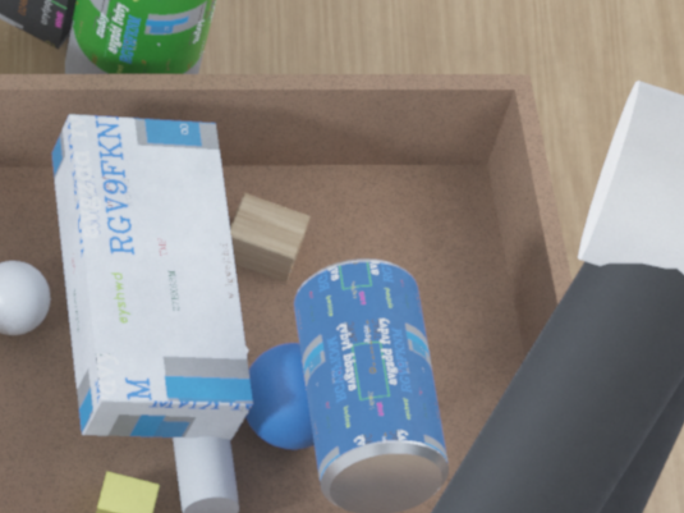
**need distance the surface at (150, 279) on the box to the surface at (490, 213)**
approximately 0.8 feet

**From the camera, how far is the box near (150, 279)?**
approximately 6.1 feet

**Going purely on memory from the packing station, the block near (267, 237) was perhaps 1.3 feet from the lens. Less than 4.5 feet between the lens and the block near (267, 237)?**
no

